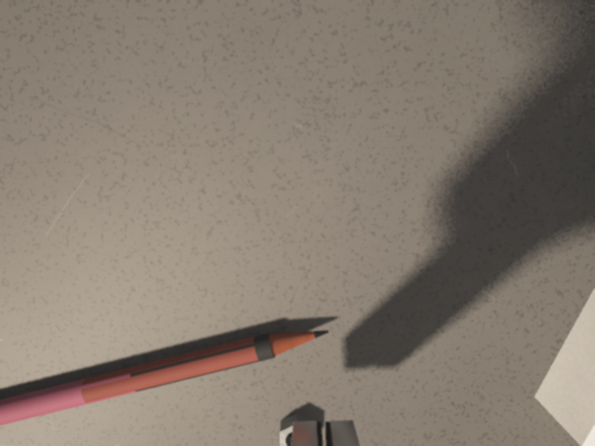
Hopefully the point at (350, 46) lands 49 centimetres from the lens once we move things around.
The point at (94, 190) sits 11.6 centimetres from the camera.
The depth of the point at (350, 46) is 11 centimetres.
